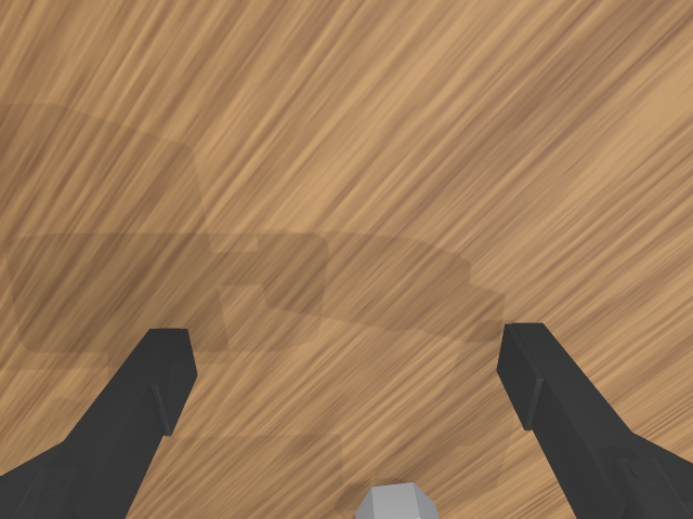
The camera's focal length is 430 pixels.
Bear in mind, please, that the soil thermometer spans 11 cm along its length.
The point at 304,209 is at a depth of 11 cm.
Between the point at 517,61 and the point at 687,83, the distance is 4 cm.
